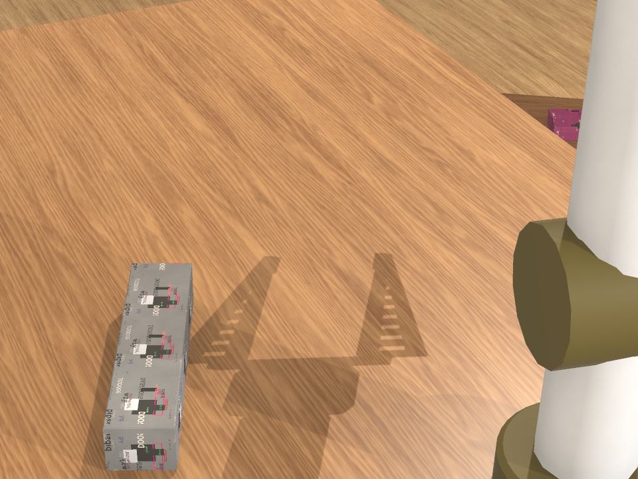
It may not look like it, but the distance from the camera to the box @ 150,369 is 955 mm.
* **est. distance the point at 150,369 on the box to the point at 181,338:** 44 mm
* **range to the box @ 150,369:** 955 mm
